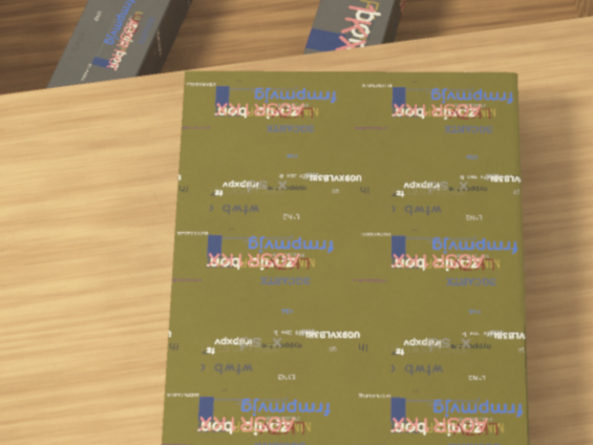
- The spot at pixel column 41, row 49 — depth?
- The depth is 54.3 inches.
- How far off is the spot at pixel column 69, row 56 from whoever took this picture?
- It's roughly 52.4 inches from the lens.
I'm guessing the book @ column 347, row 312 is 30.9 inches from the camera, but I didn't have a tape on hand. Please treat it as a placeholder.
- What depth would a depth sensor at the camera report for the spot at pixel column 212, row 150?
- 45.7 inches or so.
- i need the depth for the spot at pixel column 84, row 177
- 47.1 inches or so.
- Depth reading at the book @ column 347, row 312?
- 43.7 inches from the camera.
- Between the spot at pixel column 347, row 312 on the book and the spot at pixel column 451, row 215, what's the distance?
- Around 2.9 inches.
